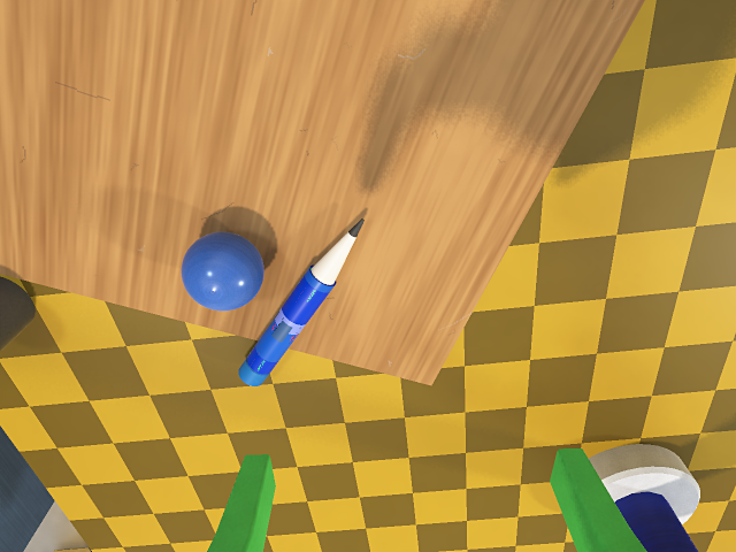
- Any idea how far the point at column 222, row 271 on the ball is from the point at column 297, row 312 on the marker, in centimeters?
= 5.1
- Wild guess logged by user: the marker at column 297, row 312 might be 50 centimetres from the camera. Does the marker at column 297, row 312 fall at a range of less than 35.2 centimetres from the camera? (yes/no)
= Yes.
